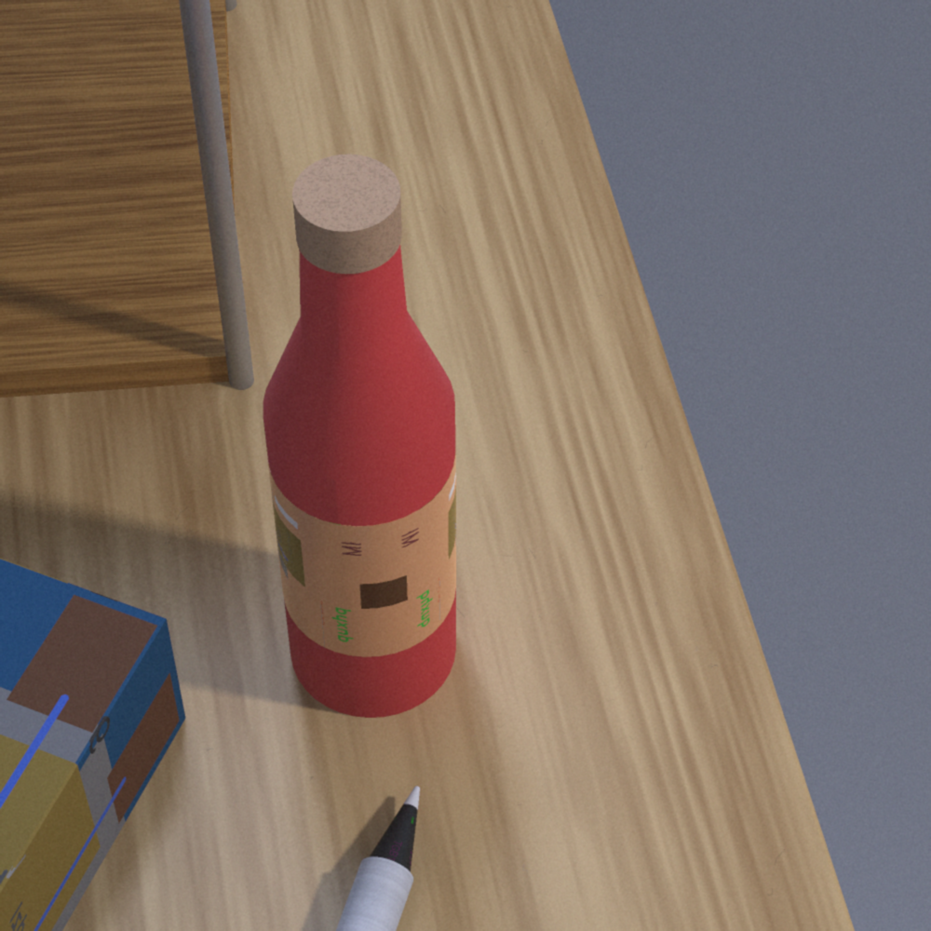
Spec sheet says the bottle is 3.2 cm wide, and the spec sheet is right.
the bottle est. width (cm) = 3.2
